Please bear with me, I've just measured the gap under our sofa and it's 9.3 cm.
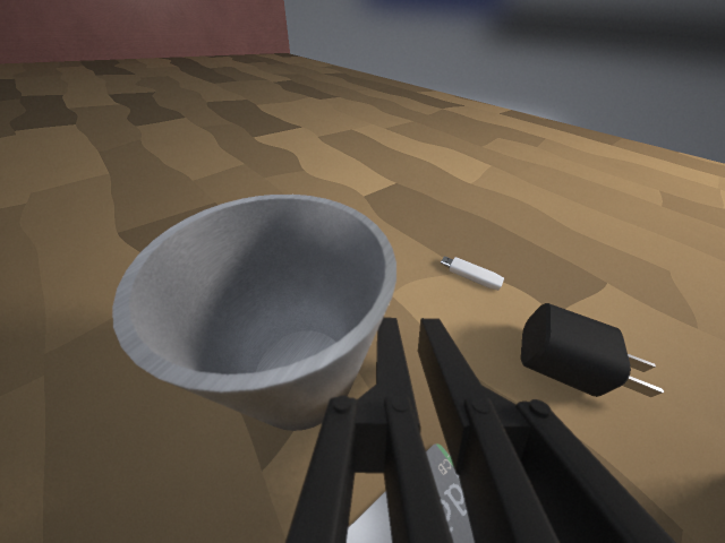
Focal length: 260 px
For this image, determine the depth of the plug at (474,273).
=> about 16.8 cm
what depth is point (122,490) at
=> about 9.1 cm
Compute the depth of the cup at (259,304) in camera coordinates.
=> about 11.2 cm
